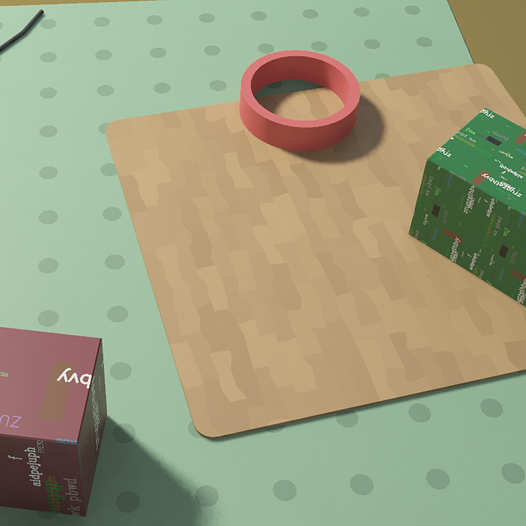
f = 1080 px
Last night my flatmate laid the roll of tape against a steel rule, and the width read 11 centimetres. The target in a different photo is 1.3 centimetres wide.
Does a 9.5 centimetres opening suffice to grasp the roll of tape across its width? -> No.
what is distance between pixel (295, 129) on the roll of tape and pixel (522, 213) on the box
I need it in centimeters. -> Around 23.7 centimetres.
